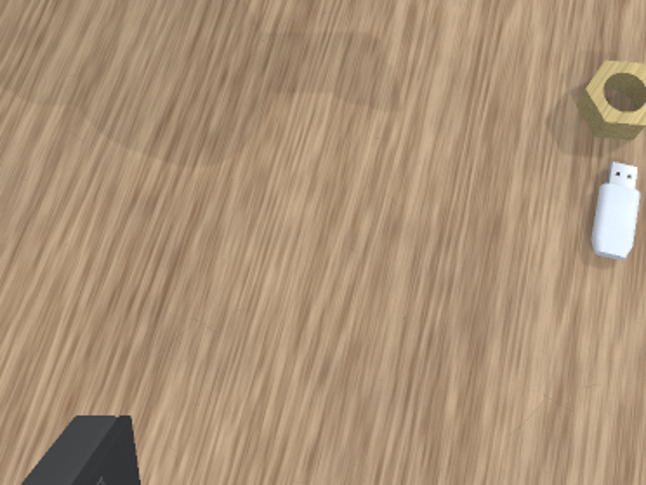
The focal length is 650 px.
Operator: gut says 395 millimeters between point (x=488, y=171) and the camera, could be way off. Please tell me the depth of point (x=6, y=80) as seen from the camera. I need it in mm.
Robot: About 334 millimeters.
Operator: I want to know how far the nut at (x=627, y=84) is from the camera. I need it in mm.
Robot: About 293 millimeters from the camera.
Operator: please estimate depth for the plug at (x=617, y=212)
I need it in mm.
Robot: Depth: 278 millimeters.
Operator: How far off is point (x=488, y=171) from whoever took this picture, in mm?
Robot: It's roughly 298 millimeters from the lens.
